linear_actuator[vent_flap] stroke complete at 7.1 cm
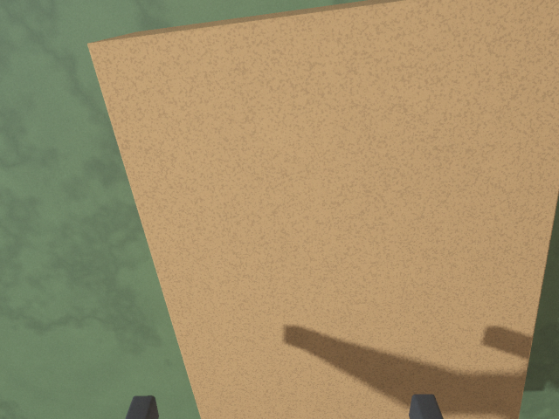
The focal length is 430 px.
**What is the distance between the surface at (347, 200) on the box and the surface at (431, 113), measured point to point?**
around 4 cm

